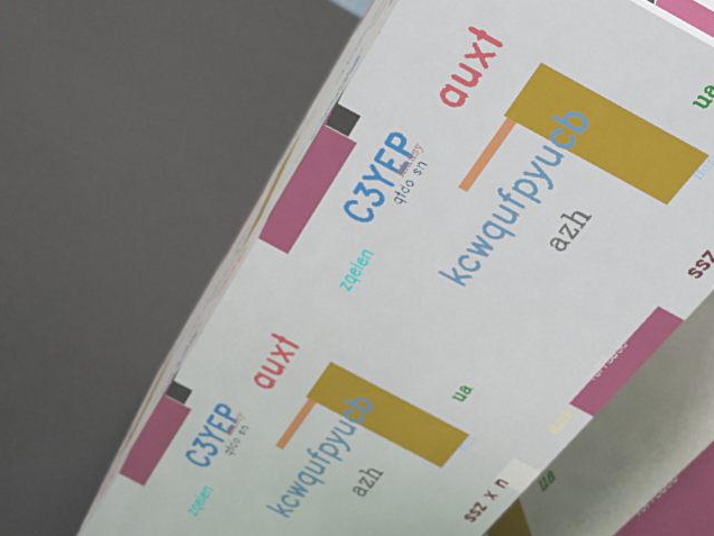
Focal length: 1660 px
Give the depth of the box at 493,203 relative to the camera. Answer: 10.8 in
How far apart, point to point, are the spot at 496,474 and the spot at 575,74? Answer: 3.8 in
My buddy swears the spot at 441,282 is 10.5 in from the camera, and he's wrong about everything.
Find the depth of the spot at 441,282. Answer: 11.4 in
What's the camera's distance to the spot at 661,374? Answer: 14.6 in
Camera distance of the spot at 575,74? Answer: 10 in
